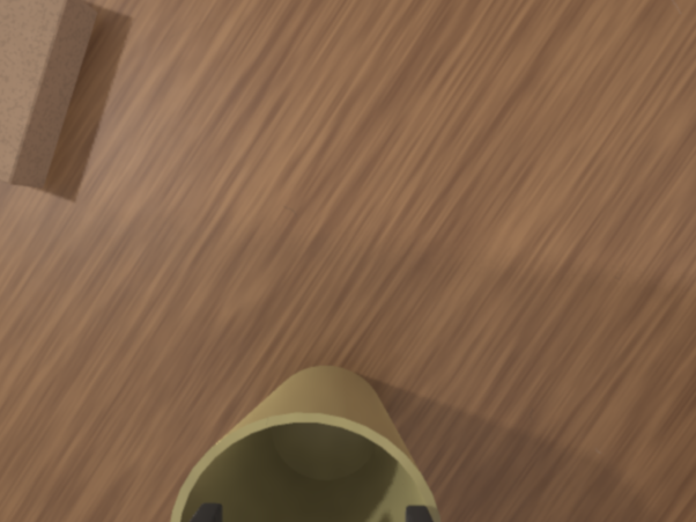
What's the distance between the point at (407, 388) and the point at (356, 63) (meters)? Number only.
0.163

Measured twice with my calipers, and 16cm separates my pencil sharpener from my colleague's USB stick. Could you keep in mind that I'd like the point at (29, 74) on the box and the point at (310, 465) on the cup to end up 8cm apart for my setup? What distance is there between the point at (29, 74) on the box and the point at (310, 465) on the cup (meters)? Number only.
0.225

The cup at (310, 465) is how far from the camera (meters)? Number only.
0.285

